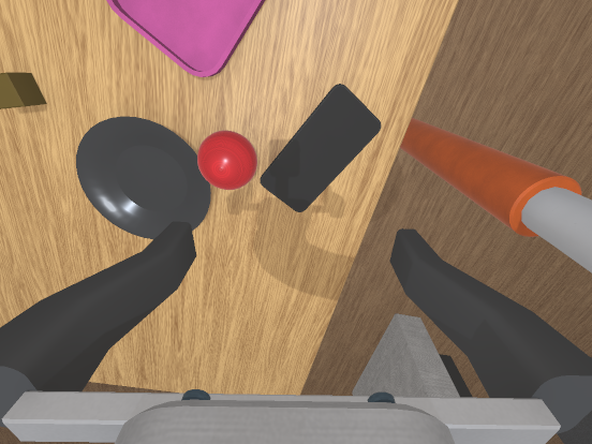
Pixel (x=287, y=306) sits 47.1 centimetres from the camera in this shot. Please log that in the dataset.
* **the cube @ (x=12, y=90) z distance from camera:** 29 centimetres
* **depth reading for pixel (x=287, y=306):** 47.1 centimetres
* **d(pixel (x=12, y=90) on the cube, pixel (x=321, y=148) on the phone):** 32.8 centimetres
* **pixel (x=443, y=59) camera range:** 108.9 centimetres
